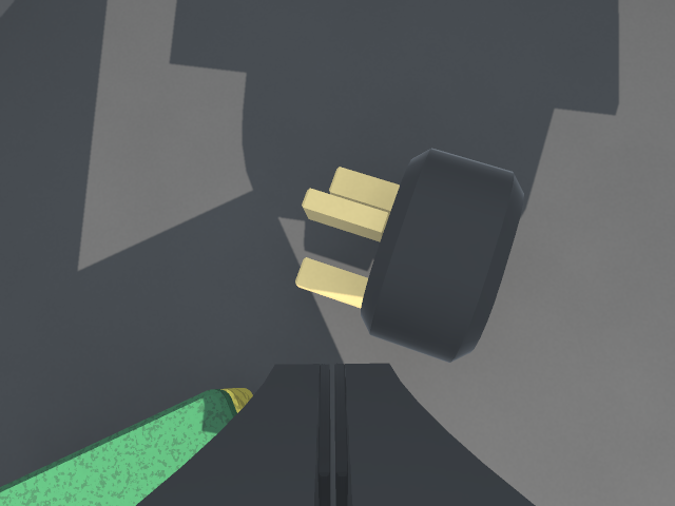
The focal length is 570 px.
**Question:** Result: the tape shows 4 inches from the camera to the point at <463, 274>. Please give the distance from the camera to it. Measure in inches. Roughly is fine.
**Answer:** 4 inches

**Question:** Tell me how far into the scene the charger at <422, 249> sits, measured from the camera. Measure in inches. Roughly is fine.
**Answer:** around 4 inches

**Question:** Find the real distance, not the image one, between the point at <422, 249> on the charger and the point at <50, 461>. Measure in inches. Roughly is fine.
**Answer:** around 4 inches

